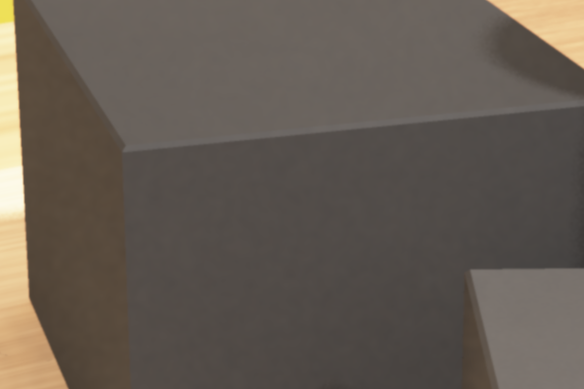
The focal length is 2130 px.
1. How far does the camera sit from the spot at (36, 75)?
414 mm.
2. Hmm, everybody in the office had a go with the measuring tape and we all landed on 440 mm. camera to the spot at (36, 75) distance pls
440 mm.
